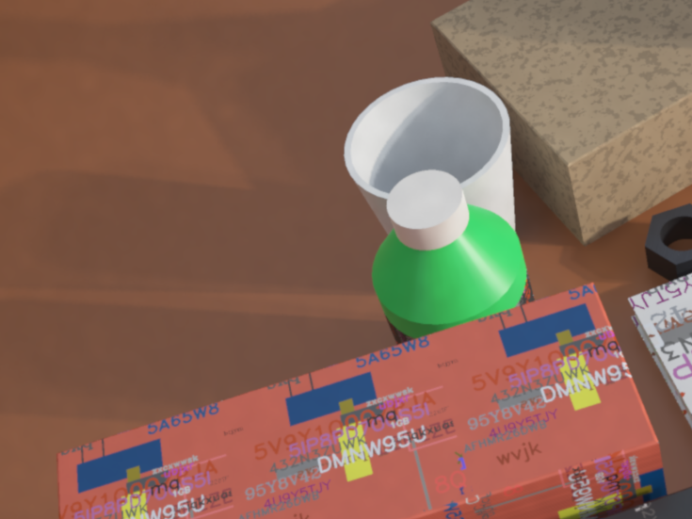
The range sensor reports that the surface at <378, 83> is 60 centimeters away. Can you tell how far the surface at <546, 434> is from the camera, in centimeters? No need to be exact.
27

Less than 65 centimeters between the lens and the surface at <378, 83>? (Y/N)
Y.

